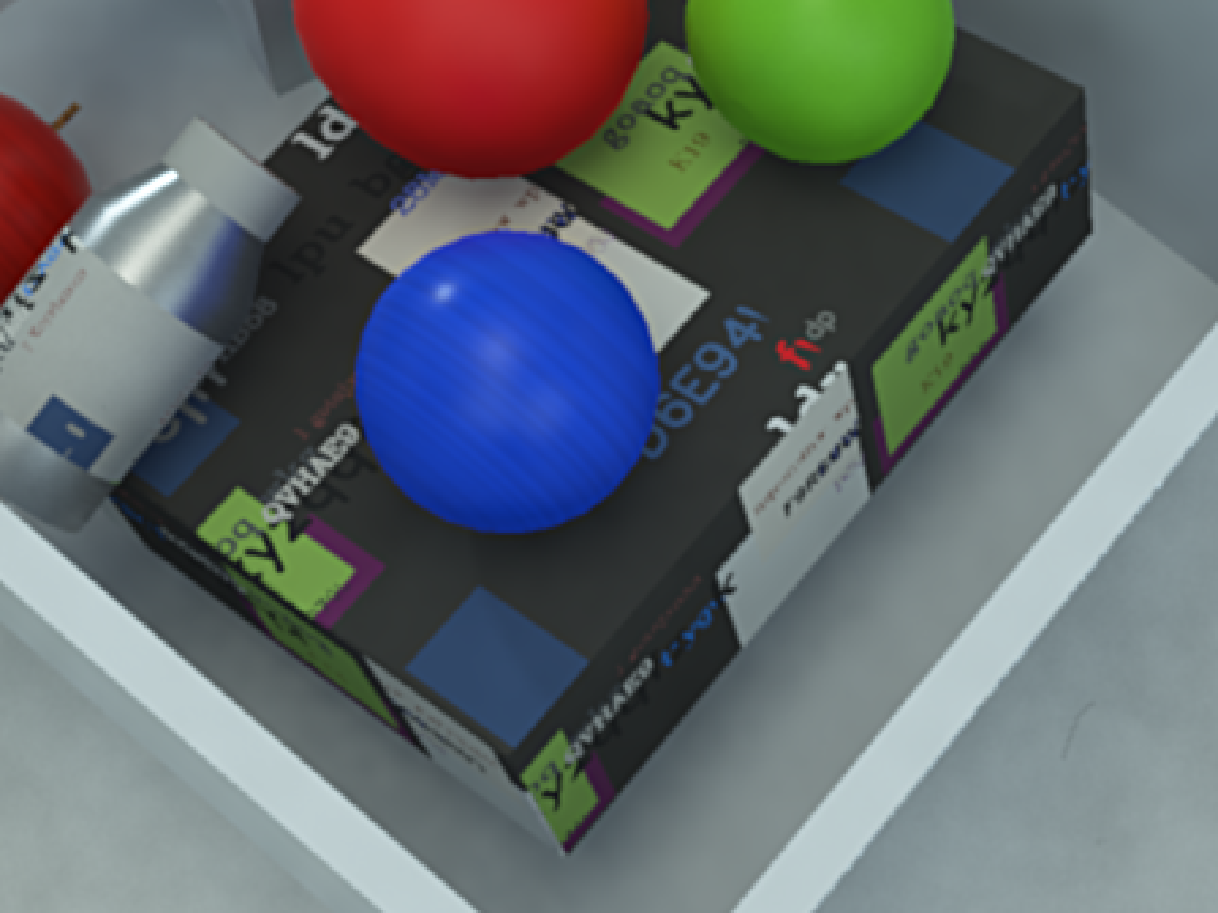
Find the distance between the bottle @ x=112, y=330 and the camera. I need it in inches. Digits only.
20.8
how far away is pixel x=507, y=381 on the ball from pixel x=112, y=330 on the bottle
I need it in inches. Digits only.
4
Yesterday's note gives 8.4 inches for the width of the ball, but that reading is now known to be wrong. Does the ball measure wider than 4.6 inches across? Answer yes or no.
no
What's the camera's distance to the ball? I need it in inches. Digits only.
19.1
